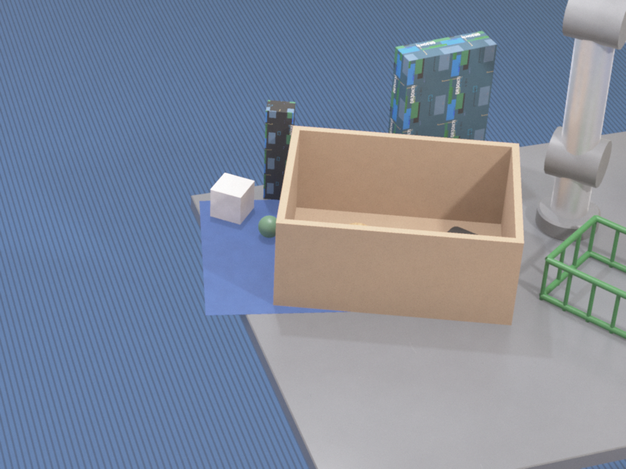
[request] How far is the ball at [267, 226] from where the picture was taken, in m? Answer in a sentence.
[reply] The ball at [267, 226] has a depth from the camera of 2.71 m.
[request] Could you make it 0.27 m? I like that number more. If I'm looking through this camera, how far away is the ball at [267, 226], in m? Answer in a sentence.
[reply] The distance between the lens and the ball at [267, 226] is 2.71 m.
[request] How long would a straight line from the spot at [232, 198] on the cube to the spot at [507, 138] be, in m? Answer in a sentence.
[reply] The spot at [232, 198] on the cube and the spot at [507, 138] are 1.94 m apart.
